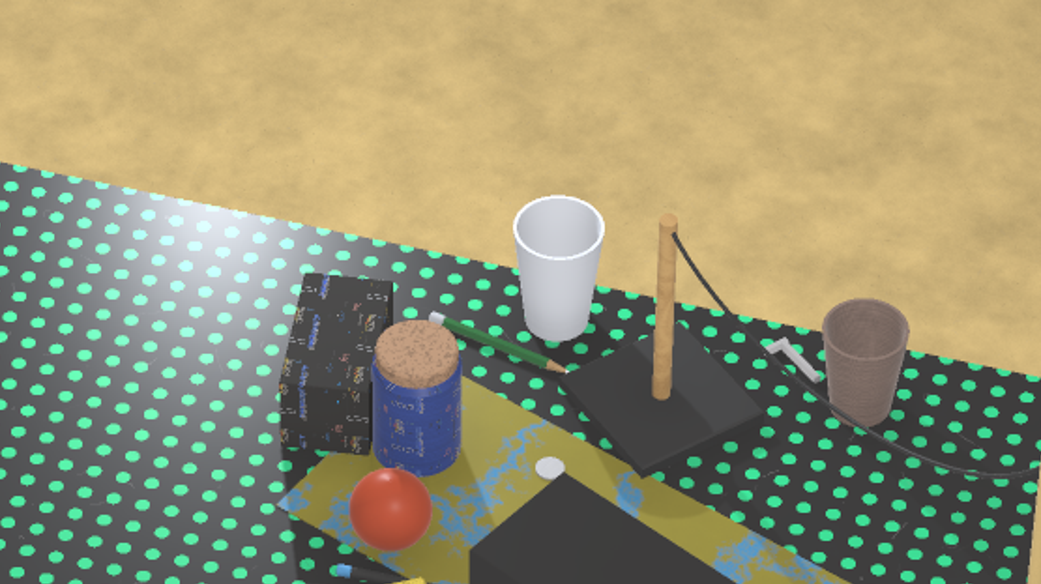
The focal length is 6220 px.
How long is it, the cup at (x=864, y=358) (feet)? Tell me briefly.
I make the cup at (x=864, y=358) about 0.3 ft.
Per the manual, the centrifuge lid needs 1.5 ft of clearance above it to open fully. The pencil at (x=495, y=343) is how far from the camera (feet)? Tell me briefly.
Its depth is about 16.8 ft.
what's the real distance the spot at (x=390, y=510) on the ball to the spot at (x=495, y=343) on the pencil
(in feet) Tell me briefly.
approx 0.8 ft
